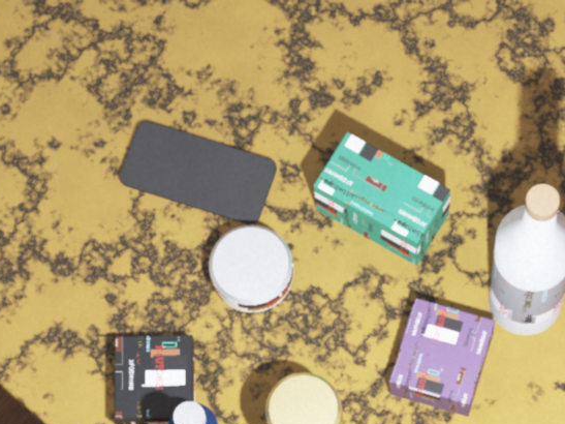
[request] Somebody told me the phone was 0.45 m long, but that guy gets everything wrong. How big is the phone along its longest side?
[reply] Roughly 0.15 m.
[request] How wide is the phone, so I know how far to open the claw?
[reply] Roughly 0.07 m.
